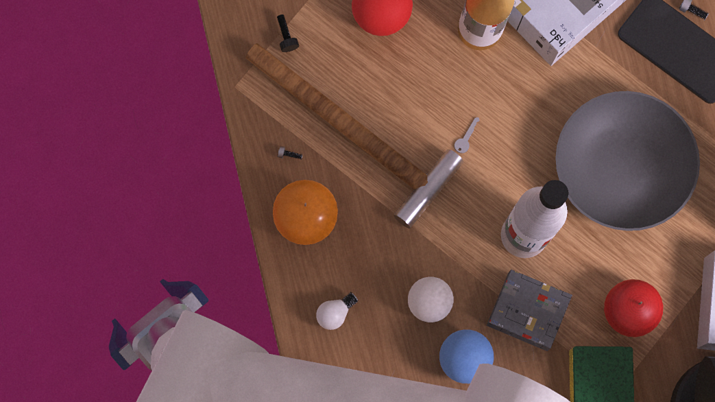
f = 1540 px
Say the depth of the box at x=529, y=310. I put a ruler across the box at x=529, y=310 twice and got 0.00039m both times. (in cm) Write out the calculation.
0.00039m can't be right, so I'll go by the picture.
Physical size ≈ 8.4 cm
Edges: (498, 297), (560, 323)
Size in the image = √((560 - 498)² + (323 - 297)²) = 67 px
Depth = focal length · physical size / size in the image = 1540 · 8.4 / 67 = 193.1 cm
